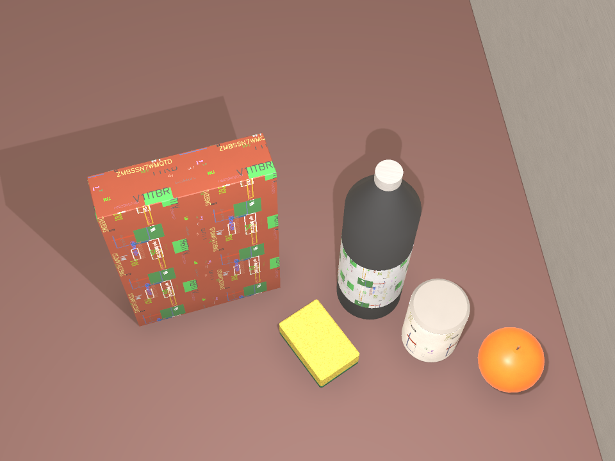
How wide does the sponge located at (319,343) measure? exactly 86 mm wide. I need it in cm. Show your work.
True span = 8.6 cm, as given
Answer: 8.6 cm
